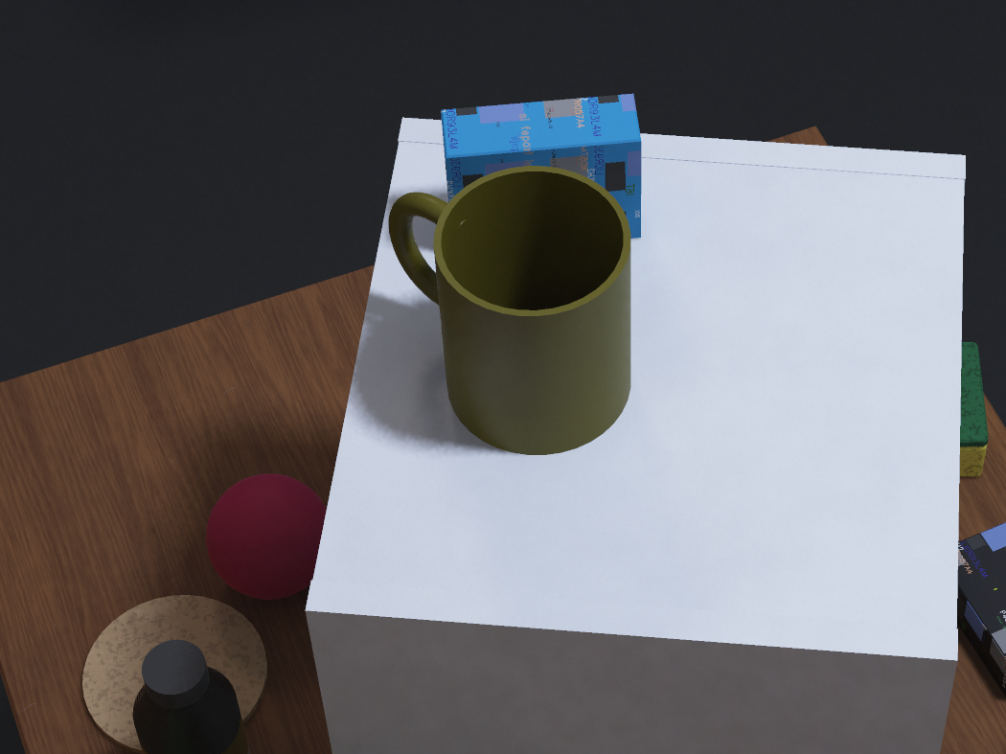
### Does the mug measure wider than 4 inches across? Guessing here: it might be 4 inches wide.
No

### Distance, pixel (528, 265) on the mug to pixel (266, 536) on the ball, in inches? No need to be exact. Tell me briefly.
It's about 12 inches.

